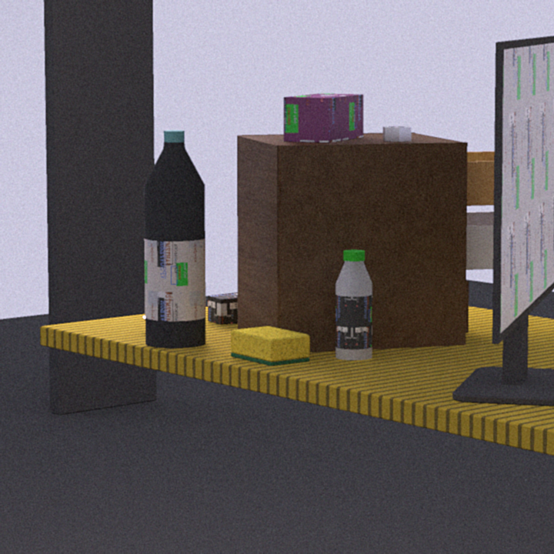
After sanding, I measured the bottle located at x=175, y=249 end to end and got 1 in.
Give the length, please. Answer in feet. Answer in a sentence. I think there's been a mix-up: it looks like 1 ft, not 1 in.
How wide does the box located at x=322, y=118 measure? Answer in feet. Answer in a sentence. I'd estimate 0.2 ft.
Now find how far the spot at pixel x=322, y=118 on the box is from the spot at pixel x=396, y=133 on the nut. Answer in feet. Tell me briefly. Somewhere around 0.4 ft.
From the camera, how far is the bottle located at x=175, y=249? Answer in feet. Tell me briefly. Somewhere near 10 ft.
